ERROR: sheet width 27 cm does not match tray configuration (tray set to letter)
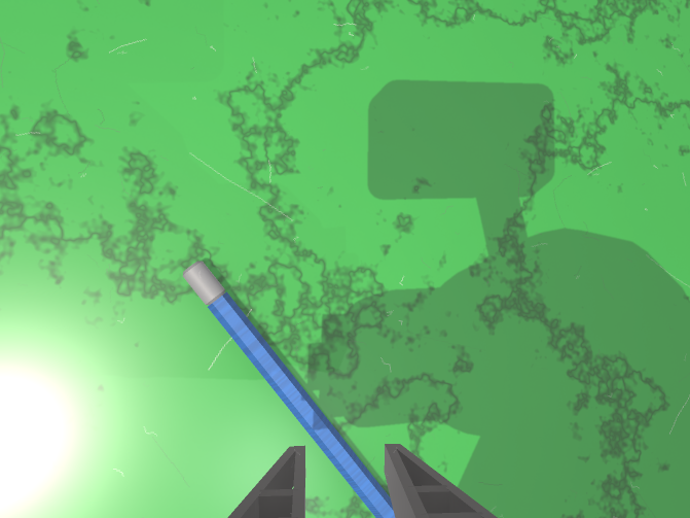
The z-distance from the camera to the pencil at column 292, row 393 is 18 cm.
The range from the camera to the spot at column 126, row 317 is 18 cm.
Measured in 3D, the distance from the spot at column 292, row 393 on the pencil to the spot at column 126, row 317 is 6 cm.
